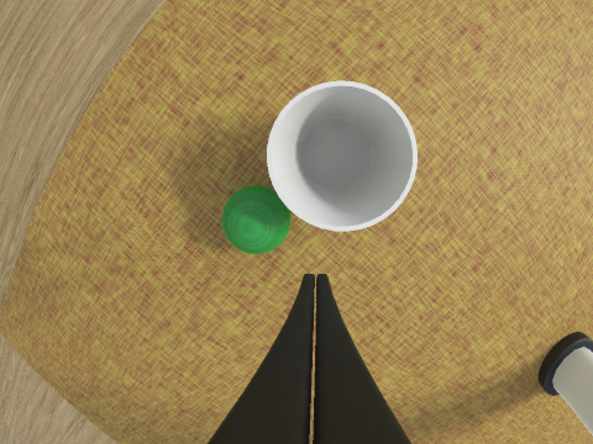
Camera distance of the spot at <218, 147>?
10.8 inches

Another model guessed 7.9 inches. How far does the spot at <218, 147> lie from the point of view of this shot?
10.8 inches

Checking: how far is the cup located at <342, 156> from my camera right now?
10.5 inches

